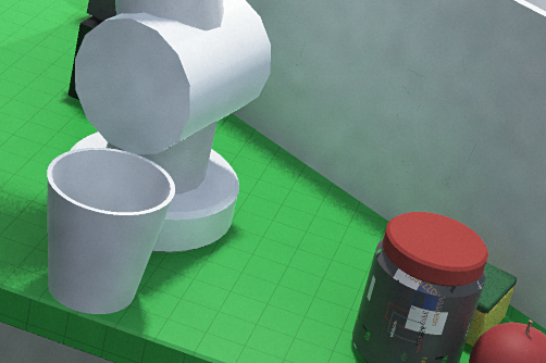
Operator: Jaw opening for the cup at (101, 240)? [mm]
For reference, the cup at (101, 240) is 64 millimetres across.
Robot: 64 millimetres
